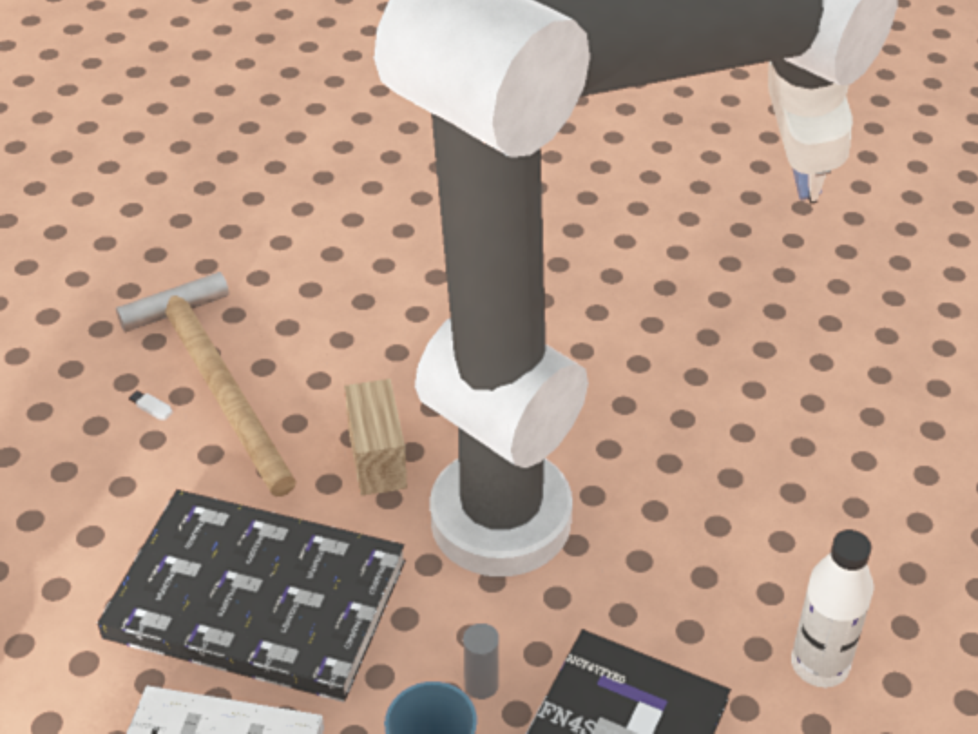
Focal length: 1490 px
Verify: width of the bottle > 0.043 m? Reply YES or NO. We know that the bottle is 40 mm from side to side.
NO.
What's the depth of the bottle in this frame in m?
0.984
